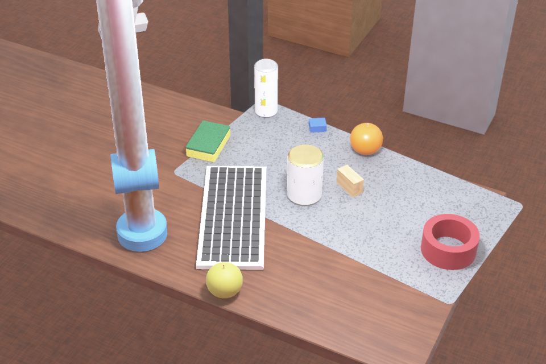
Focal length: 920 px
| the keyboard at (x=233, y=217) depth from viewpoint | 1.9 m |
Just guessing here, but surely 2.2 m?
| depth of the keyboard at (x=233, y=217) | 1.9 m |
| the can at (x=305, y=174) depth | 1.9 m |
